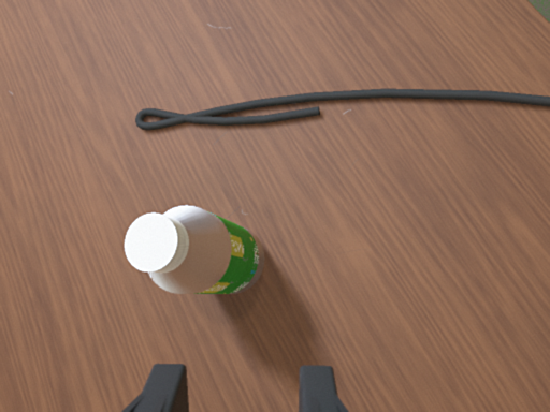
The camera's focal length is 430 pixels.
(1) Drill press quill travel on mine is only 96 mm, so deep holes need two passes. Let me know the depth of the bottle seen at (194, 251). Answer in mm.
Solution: 231 mm
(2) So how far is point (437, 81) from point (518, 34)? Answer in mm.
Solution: 62 mm
